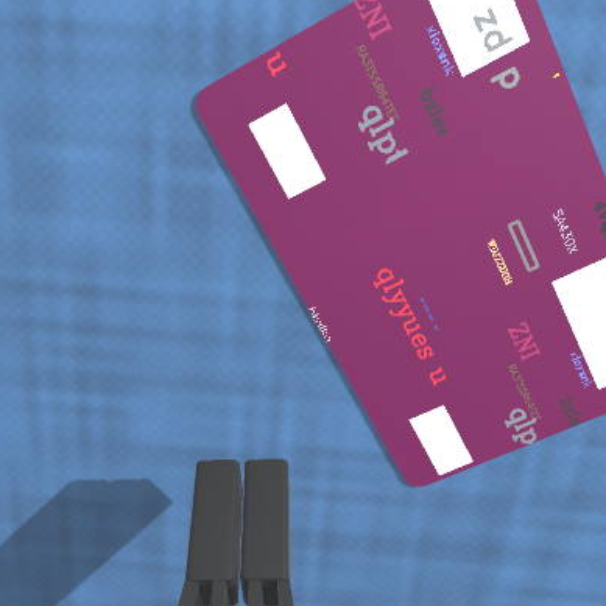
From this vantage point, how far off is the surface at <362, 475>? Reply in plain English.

That's 14.9 cm.

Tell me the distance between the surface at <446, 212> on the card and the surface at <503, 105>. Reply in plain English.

That's roughly 1.9 cm.

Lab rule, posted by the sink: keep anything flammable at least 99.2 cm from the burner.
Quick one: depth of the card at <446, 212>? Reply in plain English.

Depth: 12.8 cm.

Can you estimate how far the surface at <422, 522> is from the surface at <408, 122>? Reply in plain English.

Roughly 8 cm.

